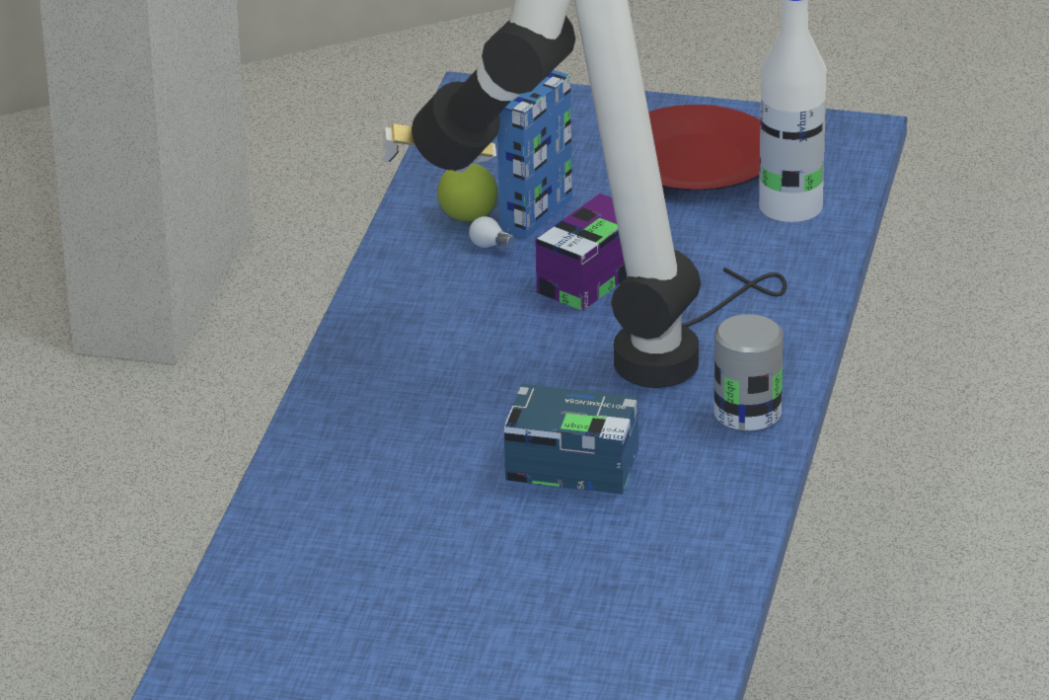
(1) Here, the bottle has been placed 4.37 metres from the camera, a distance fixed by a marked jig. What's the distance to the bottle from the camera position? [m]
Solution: 4.37
